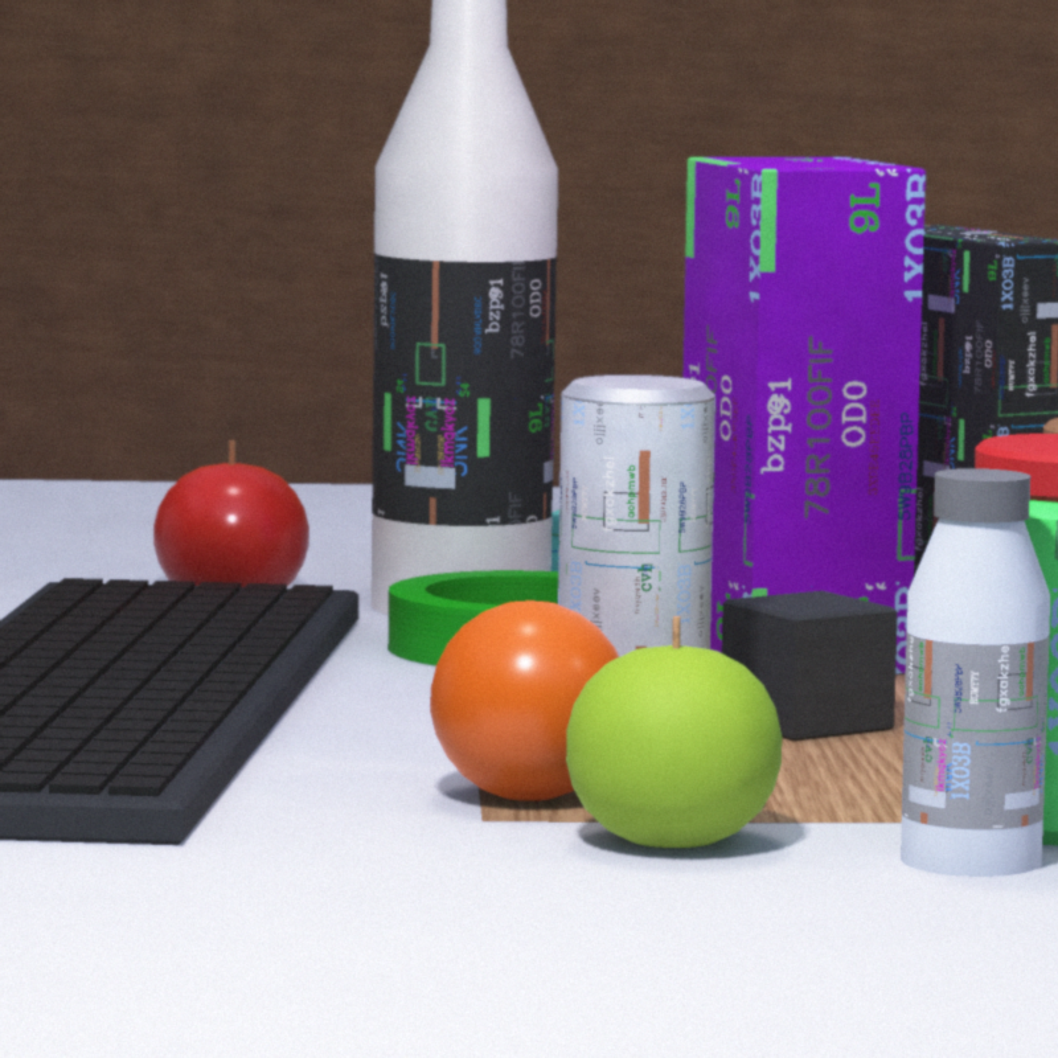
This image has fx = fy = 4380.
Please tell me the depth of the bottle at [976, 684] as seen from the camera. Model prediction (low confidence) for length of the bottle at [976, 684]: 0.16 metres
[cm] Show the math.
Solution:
Physical span ≈ 12.7 cm
Opposite edges: (970, 876), (983, 470)
Apparent span = √((983 − 970)² + (876 − 470)²) = 406 px
Distance = focal length × physical span ÷ apparent span = 4380 × 12.7 ÷ 406 = 137.0 cm
